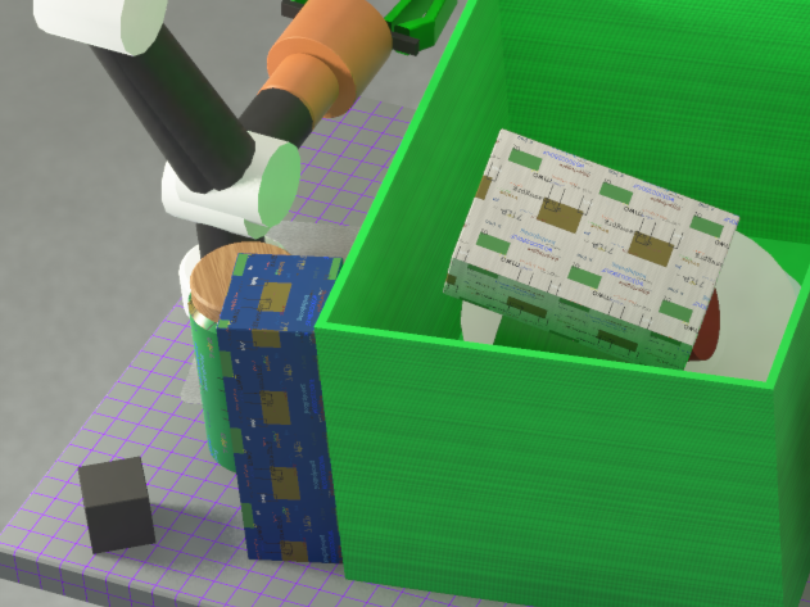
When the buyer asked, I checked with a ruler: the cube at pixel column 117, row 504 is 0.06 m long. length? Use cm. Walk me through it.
Physical size ≈ 6.0 cm (from the question)
Answer: 6.0 cm
